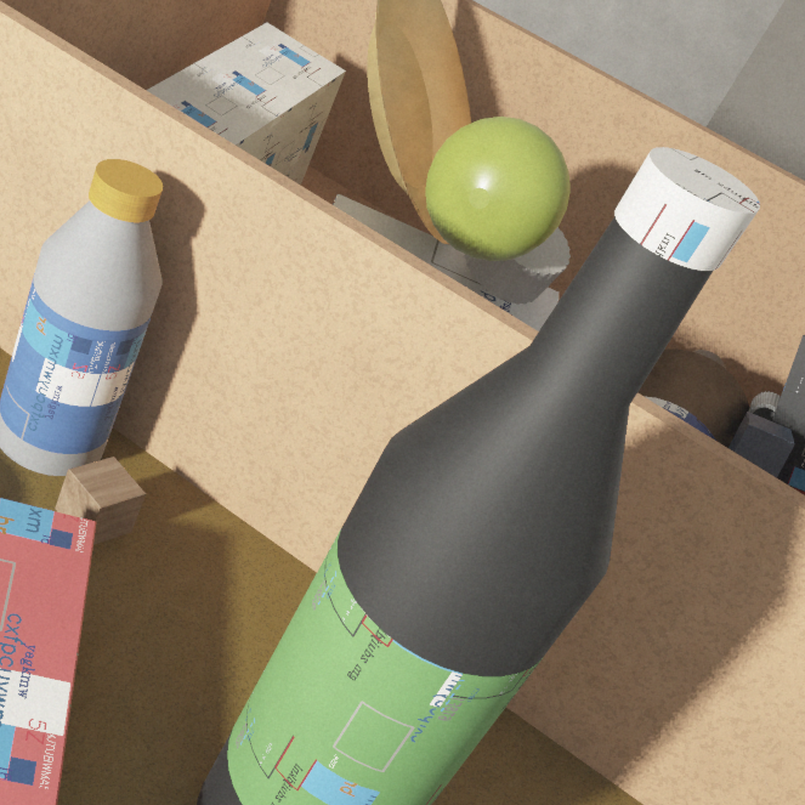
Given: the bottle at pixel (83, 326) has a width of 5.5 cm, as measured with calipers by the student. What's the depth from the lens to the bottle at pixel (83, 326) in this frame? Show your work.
True size ≈ 5.5 cm (from the question)
Opposite edges: (28, 298), (143, 336)
Apparent size = √((143 − 28)² + (336 − 298)²) = 121 px
Focal length ≈ 1200 px
Distance from the camera = focal length × true size / apparent size = 1200 × 5.5 / 121 = 54.5 cm
